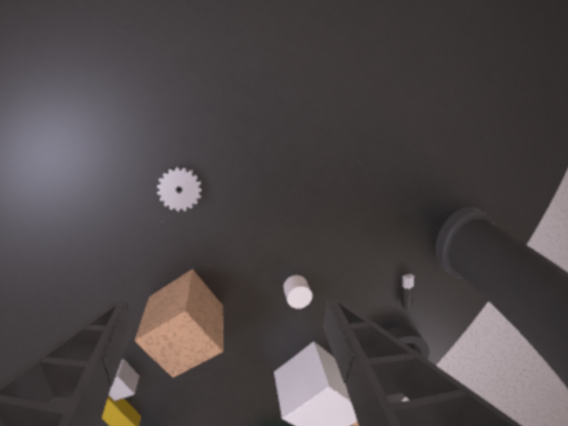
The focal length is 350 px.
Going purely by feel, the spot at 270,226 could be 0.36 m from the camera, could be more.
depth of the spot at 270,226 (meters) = 0.368
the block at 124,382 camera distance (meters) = 0.365
